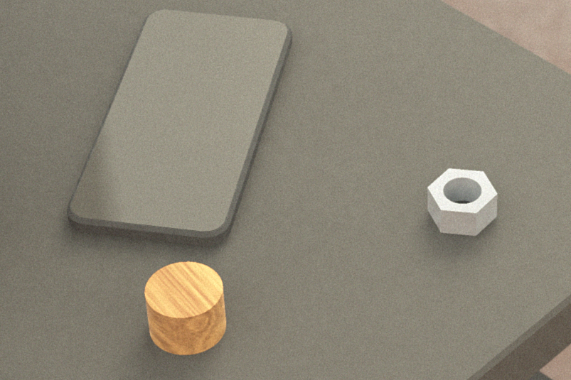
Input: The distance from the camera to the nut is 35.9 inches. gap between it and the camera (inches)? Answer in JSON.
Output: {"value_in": 35.9}
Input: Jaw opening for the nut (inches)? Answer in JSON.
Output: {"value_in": 1.1}
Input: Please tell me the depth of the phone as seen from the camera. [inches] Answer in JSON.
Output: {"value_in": 37.7}
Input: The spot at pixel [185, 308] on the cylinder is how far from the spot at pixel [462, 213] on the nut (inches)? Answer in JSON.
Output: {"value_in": 4.9}
